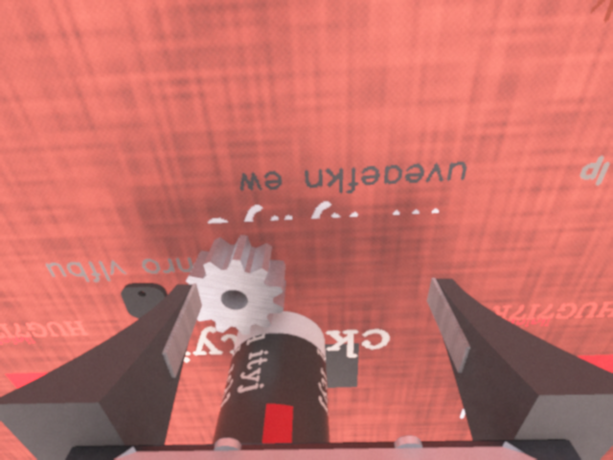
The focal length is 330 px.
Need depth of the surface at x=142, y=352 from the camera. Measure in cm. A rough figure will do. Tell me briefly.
Depth: 8 centimetres.

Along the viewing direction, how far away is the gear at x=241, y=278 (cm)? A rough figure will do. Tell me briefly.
Its depth is about 14 centimetres.

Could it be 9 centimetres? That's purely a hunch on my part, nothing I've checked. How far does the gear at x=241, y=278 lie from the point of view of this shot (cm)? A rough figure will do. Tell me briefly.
Somewhere near 14 centimetres.

